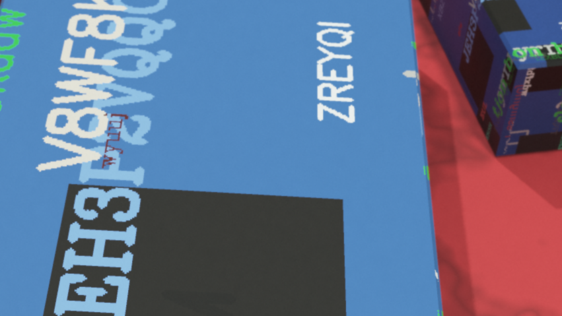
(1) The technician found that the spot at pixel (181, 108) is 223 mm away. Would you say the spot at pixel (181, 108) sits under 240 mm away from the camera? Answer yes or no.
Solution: Yes.
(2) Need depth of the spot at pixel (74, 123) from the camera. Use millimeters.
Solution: 218 mm.
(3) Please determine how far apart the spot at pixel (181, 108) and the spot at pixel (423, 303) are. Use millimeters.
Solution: 59 mm.
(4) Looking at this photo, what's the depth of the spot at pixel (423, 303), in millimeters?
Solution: 194 mm.
